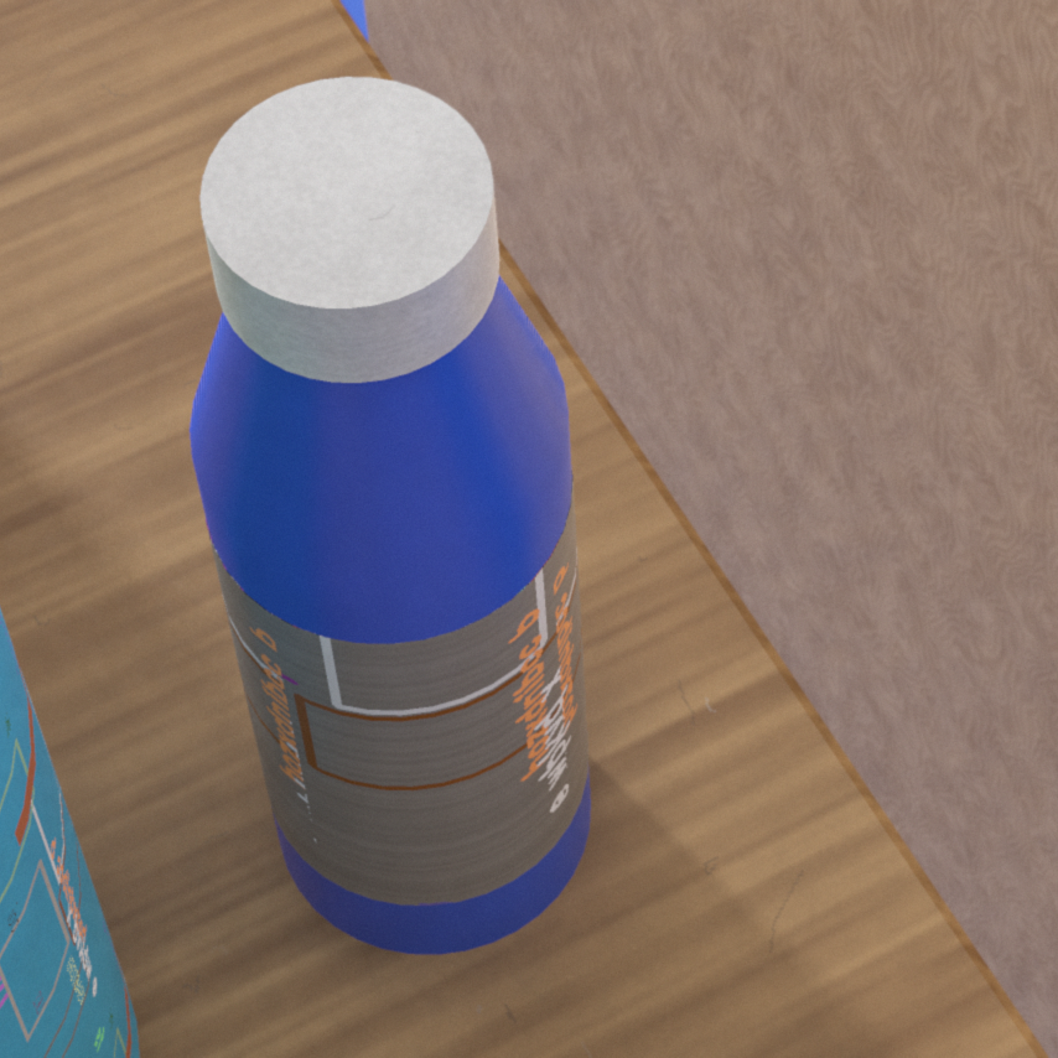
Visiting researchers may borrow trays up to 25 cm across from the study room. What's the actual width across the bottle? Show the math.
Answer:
Depth ≈ 38.6 cm
Edges: (208, 529), (574, 502)
Apparent size = √((574 − 208)² + (529 − 502)²) = 367 px
Focal length ≈ 3410 px
Physical size = depth × apparent size ÷ focal length = 38.6 × 367 ÷ 3410 = 4.2 cm
